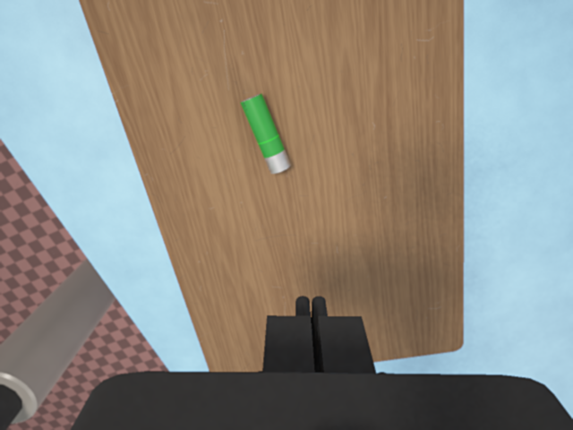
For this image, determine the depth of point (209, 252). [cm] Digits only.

40.3

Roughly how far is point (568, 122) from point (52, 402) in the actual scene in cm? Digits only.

209.4

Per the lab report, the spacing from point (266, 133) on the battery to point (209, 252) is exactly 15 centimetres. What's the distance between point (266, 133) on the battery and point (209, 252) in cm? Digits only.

15

